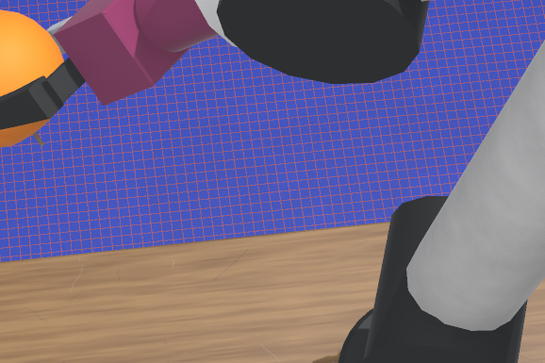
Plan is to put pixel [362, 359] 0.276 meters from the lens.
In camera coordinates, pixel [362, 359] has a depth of 1.456 meters.
